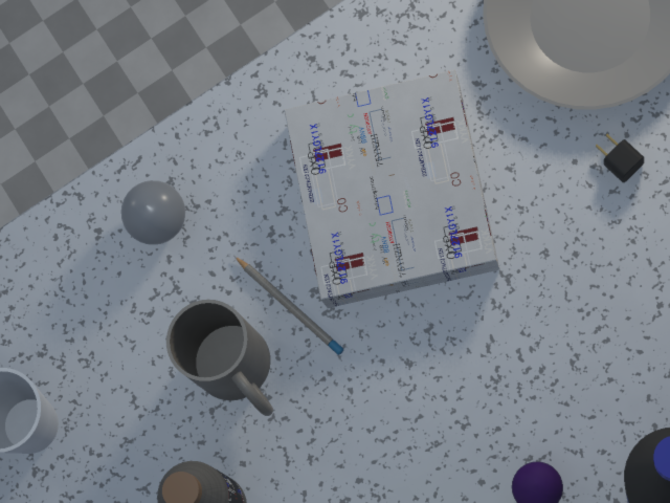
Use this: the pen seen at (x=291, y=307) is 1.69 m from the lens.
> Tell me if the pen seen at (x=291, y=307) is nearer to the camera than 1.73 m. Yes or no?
Yes.
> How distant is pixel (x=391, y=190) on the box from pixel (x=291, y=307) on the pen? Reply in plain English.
Straight-line distance, pixel (x=291, y=307) on the pen to pixel (x=391, y=190) on the box: 0.13 m.
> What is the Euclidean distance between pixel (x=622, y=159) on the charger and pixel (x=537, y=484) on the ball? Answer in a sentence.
As the crow flies, pixel (x=622, y=159) on the charger to pixel (x=537, y=484) on the ball is 0.28 m.
